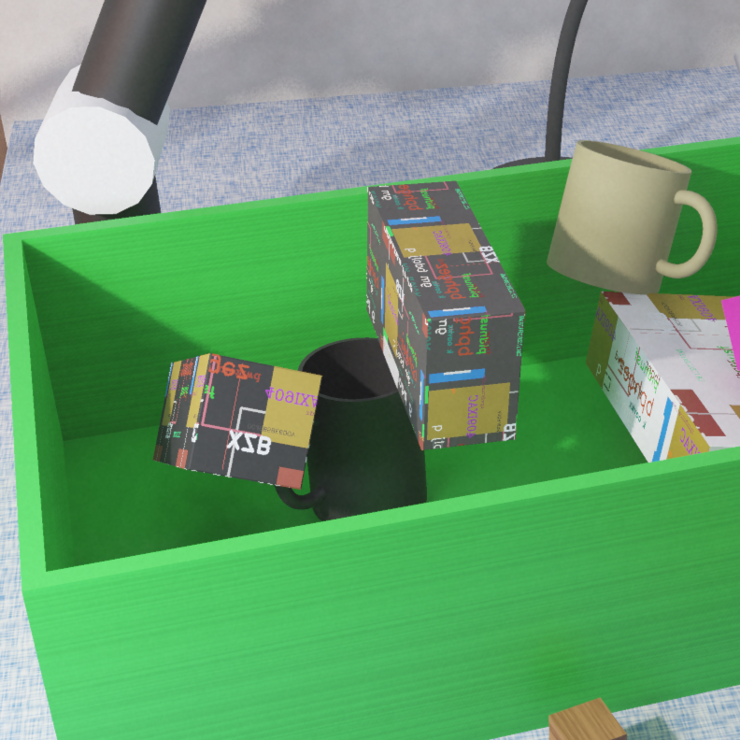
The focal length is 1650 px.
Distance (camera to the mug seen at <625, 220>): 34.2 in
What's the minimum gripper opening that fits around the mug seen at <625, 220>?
~3.3 in

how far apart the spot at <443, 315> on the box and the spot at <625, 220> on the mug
~6.5 in

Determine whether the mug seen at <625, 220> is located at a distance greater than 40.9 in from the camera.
no

